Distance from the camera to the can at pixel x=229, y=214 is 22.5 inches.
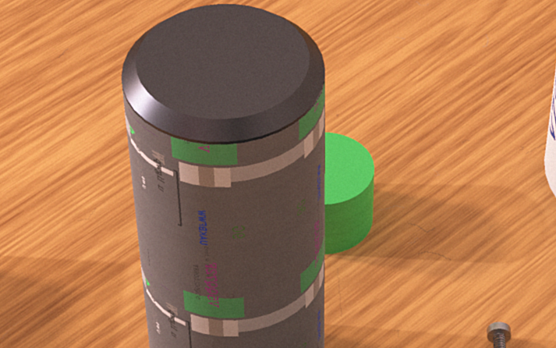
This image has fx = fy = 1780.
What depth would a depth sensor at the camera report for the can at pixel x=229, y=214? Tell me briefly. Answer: Using the given value, 22.5 inches.
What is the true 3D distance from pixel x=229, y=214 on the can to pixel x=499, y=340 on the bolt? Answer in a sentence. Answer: It comes to 6.4 inches.
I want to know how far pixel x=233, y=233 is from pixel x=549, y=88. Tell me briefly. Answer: Straight line: 10.5 inches.
